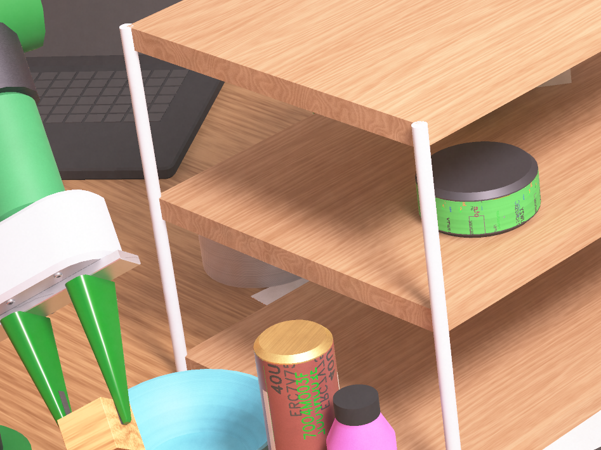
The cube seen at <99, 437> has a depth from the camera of 4.2 feet.
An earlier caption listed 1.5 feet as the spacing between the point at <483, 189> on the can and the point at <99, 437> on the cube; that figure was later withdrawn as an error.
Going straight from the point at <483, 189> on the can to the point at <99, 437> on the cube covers 1.4 feet.
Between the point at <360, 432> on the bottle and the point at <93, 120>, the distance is 2.4 feet.
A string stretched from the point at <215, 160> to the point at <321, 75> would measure 1.9 feet.
